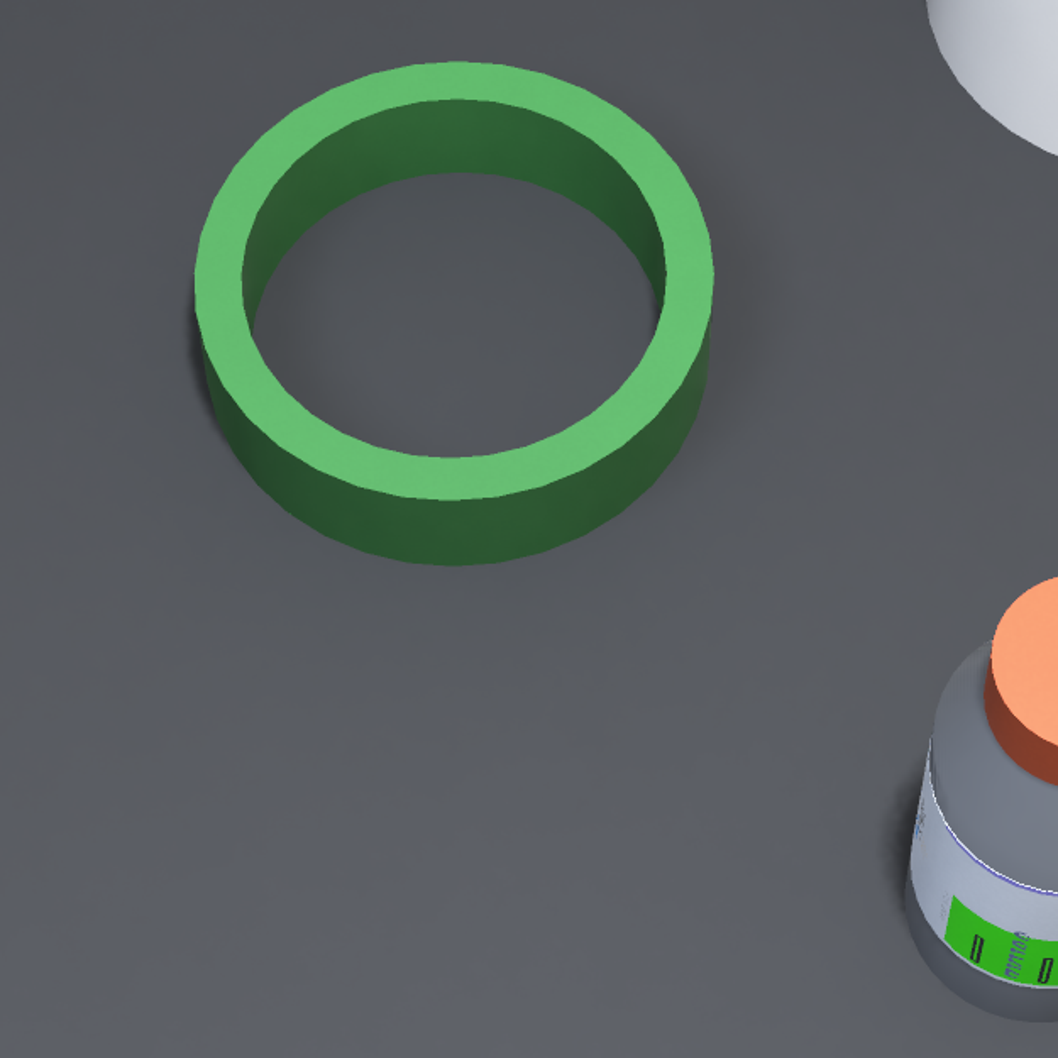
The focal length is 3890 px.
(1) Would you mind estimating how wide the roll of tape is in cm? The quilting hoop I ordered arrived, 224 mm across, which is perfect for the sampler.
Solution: It's about 9.1 centimetres across.
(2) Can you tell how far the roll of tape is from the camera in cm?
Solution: The roll of tape sits about 72.4 centimetres away.
